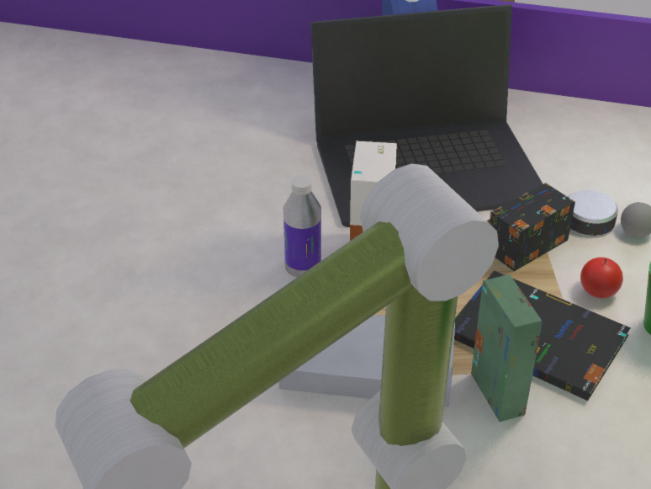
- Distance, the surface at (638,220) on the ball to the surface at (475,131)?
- 36.7 centimeters
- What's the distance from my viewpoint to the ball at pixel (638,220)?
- 160.7 centimeters
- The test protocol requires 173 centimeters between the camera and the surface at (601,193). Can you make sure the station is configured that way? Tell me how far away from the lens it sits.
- 167.6 centimeters
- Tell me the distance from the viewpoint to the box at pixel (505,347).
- 128.3 centimeters
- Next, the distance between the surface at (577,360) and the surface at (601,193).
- 36.8 centimeters
